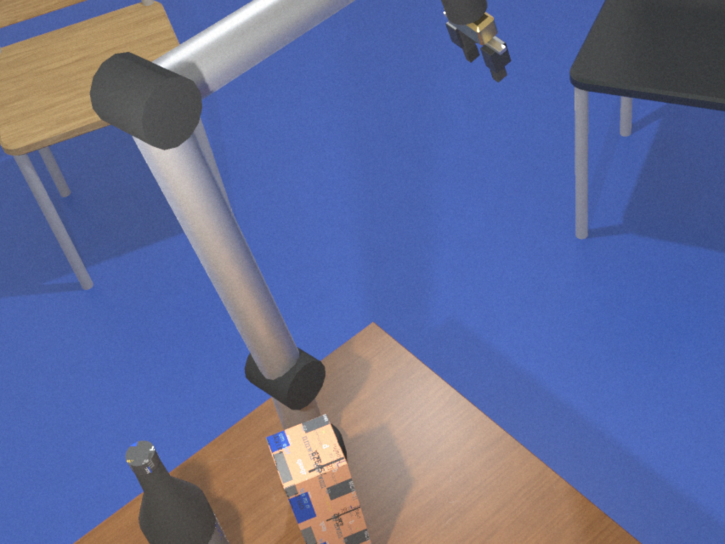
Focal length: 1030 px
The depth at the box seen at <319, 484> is 42.7 inches.
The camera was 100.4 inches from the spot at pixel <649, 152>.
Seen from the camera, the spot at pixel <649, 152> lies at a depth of 100.4 inches.
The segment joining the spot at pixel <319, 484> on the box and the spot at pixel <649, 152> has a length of 68.1 inches.
